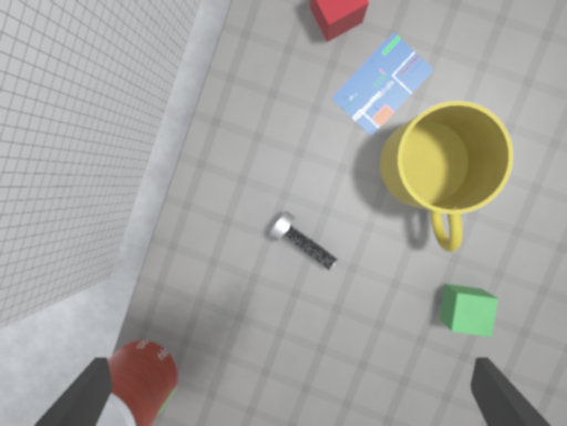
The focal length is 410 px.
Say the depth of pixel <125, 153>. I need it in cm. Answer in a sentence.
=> The camera sees pixel <125, 153> at a depth of 108.6 cm.
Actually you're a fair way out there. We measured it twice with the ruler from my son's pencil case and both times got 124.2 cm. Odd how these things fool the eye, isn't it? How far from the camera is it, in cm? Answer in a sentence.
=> The distance between the lens and pixel <125, 153> is 124.2 cm.
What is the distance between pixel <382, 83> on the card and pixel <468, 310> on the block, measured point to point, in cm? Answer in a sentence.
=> In the real scene, pixel <382, 83> on the card and pixel <468, 310> on the block are separated by 26.1 cm, point to point.
